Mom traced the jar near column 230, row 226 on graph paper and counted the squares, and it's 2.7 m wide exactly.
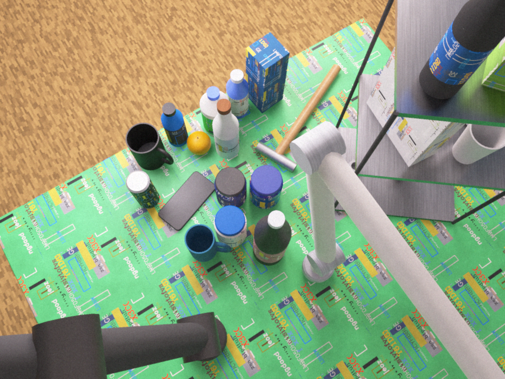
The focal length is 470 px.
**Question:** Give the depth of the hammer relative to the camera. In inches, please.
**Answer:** 47.5 inches

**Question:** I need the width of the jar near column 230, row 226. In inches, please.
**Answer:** 2.7 m can't be right. It looks like about 2.7 inches.

